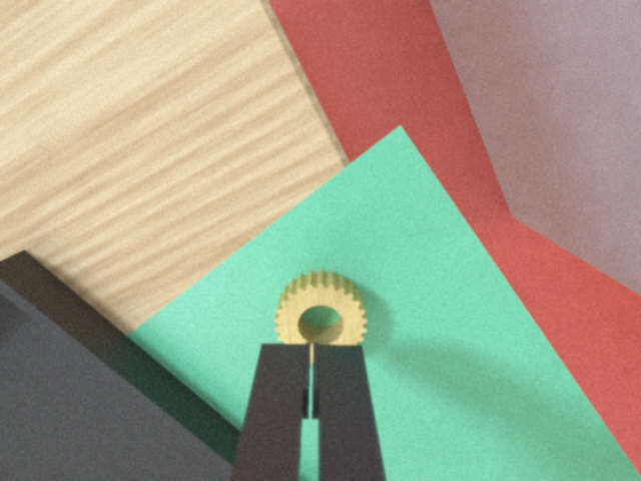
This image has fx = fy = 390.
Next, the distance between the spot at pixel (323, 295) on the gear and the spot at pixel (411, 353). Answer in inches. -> ~1.9 inches
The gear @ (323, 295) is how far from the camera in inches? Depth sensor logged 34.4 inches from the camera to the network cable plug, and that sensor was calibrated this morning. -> ~5.1 inches
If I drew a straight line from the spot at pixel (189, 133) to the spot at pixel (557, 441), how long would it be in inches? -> ~7.5 inches
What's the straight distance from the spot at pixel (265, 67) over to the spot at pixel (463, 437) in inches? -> ~6.4 inches
